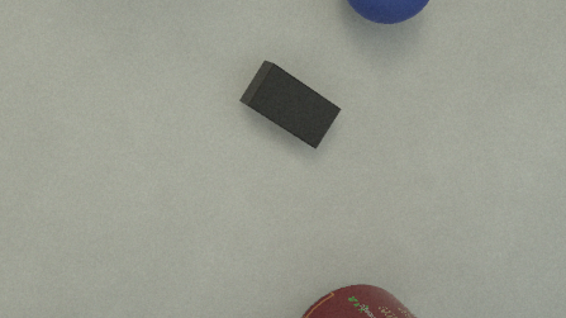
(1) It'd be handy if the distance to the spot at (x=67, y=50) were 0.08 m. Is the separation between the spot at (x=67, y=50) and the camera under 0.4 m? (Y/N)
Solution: Y.
